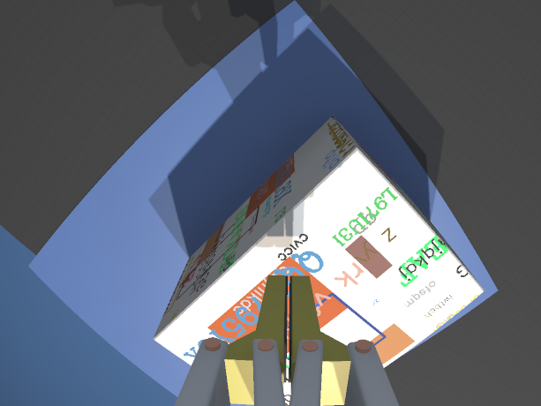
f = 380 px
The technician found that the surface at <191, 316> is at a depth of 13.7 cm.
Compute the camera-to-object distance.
It's 13.7 cm.
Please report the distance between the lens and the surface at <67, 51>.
16.8 cm from the camera.
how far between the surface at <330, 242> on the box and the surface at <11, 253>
It comes to 104.4 cm.
